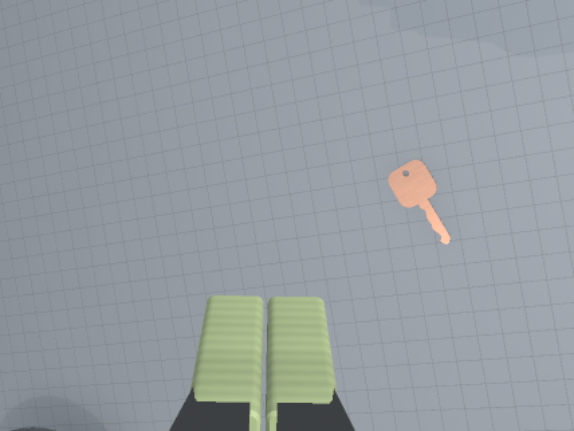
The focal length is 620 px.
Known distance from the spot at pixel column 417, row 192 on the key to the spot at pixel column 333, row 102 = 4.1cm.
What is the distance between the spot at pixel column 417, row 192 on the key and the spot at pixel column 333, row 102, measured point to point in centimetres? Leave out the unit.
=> 4.1
